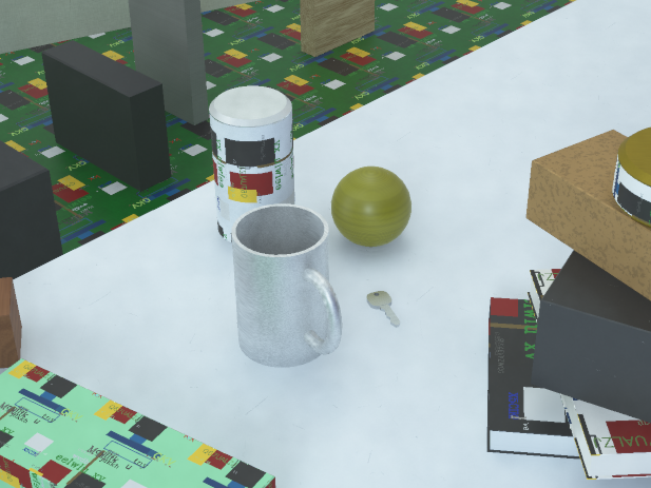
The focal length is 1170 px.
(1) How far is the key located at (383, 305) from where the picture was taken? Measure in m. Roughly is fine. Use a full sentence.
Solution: The key located at (383, 305) has a depth from the camera of 0.91 m.
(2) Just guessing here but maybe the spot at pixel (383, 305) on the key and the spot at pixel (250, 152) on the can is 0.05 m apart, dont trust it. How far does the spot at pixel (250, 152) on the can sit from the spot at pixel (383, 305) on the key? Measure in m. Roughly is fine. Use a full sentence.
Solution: Measured point to point, the spot at pixel (383, 305) on the key and the spot at pixel (250, 152) on the can are 0.16 m apart.
